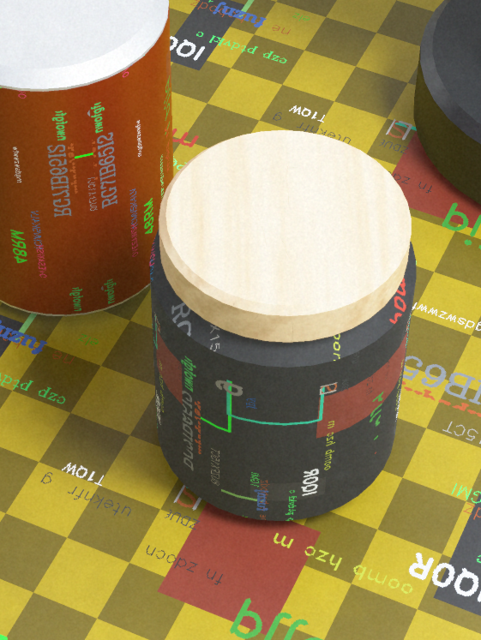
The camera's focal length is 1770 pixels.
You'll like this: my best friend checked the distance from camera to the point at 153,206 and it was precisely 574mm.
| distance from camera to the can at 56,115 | 519mm |
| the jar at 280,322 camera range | 469mm |
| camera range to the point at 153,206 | 574mm |
